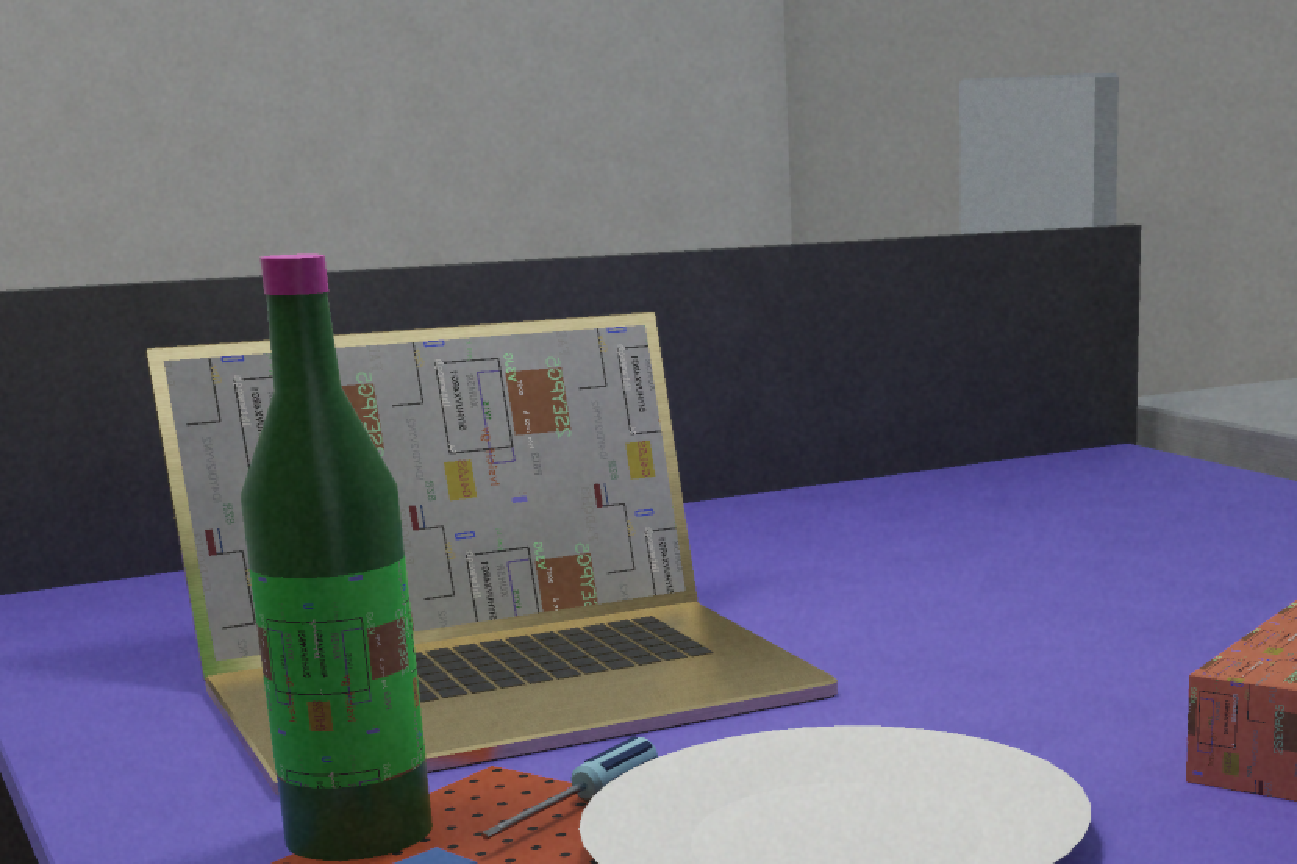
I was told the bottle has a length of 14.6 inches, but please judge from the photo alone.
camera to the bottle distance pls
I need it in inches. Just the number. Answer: 35.1
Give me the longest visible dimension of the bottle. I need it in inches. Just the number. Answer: 11.9
